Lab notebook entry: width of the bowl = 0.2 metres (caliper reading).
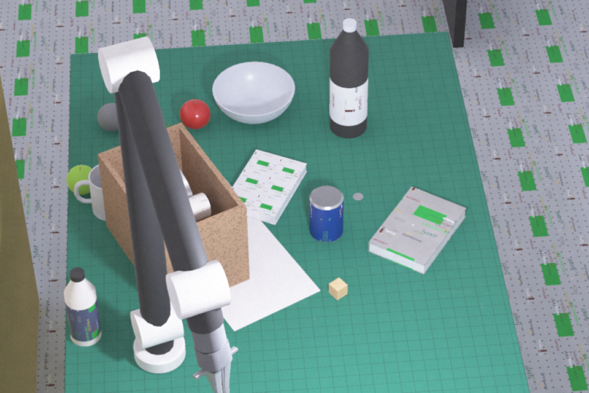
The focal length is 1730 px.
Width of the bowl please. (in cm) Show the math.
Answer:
True size ~ 20.0 cm (from the question)
So the width is 20.0 cm.
